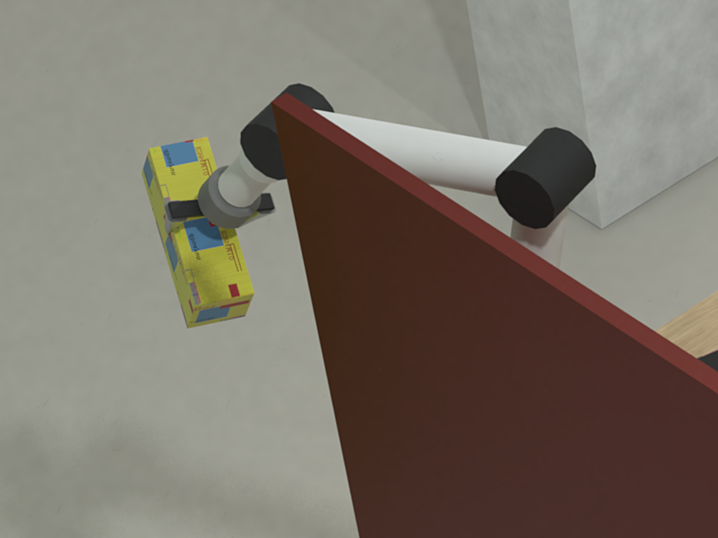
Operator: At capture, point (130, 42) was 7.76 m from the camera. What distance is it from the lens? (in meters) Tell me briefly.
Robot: The distance from the camera to point (130, 42) is 7.76 m.
